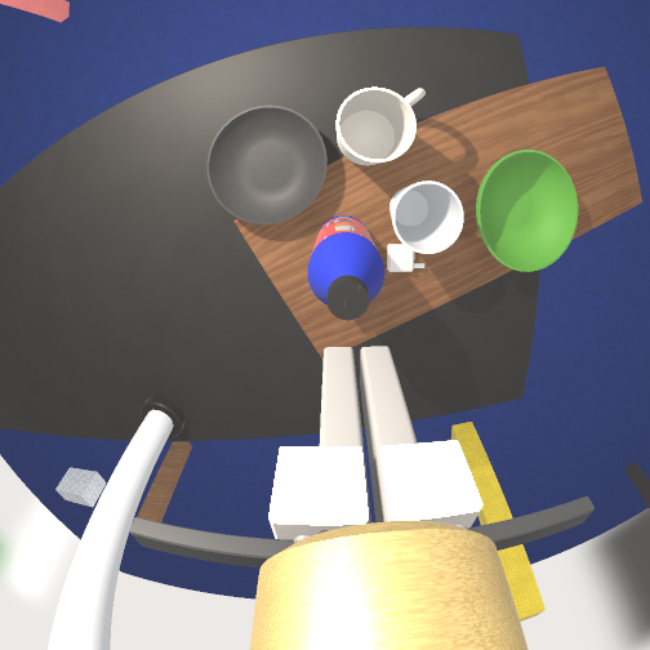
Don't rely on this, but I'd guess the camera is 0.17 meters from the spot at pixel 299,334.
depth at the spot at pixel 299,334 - 0.473 meters
